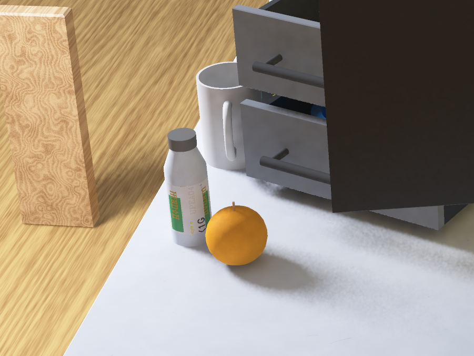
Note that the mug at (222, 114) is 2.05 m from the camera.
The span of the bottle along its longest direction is 0.13 m.
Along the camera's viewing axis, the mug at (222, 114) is 2.05 m out.
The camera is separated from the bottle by 1.93 m.
